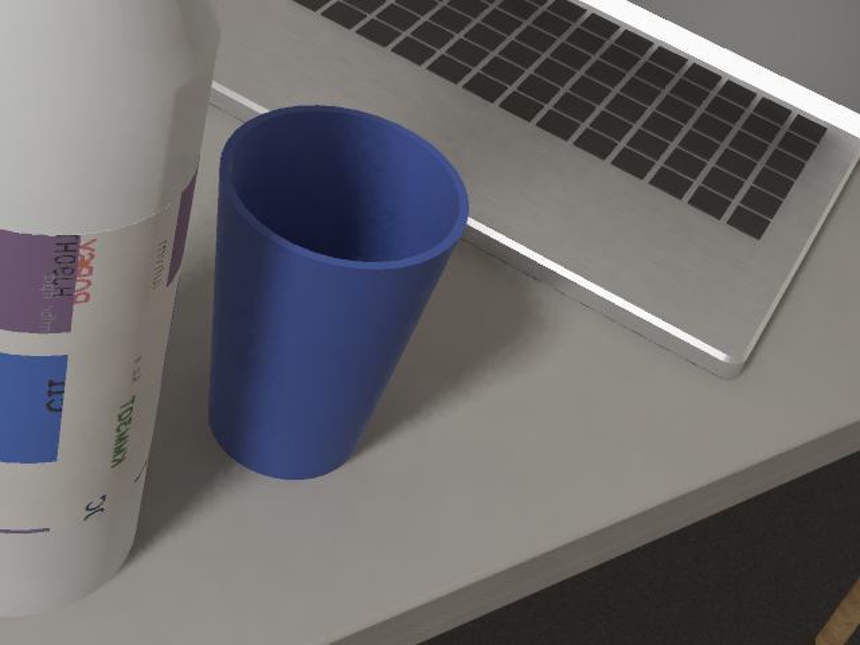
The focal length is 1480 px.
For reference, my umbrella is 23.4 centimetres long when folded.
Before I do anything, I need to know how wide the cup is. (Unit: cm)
6.7 cm
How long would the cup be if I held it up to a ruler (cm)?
12.1 cm
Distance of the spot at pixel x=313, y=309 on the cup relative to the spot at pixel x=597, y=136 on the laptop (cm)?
27.1 cm
